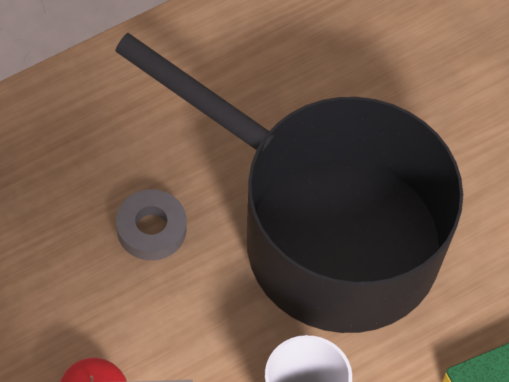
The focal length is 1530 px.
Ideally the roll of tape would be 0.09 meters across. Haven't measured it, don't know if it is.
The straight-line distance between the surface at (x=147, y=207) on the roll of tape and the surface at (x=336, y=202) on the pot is 0.19 meters.
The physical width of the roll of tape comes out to 0.07 meters.
